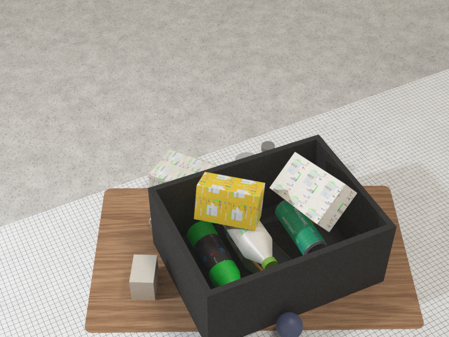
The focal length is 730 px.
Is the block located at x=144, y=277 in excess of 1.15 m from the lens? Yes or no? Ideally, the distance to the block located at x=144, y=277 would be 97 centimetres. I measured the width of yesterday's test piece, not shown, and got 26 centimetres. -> Yes.
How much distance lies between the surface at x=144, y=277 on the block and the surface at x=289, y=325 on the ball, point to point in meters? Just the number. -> 0.3
